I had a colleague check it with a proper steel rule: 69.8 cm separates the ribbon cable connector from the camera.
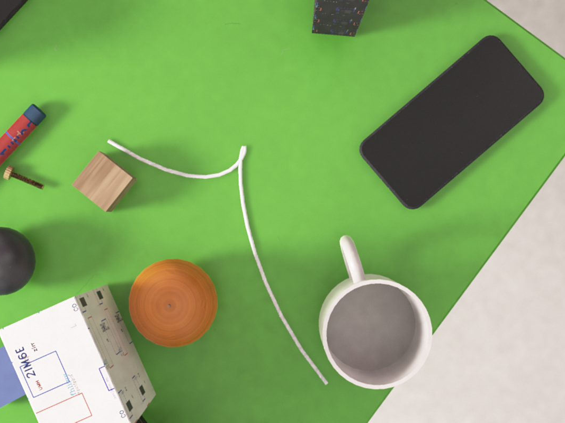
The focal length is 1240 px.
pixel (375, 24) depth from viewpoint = 105.3 cm.
